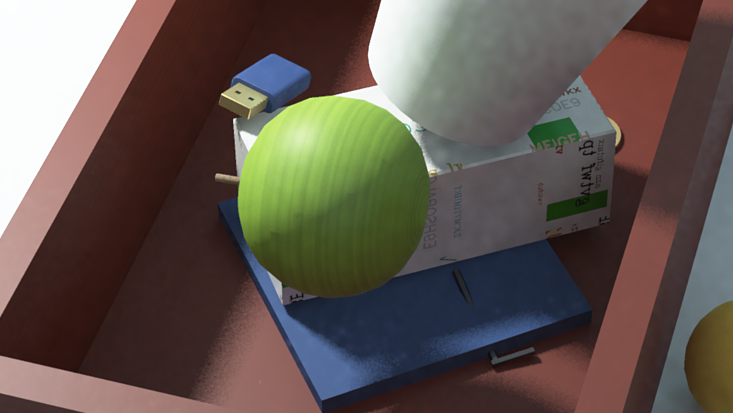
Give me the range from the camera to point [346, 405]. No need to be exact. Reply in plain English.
The range from the camera to point [346, 405] is 76 cm.

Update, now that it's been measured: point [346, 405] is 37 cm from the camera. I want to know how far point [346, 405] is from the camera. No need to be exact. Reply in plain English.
The distance between the lens and point [346, 405] is 37 cm.

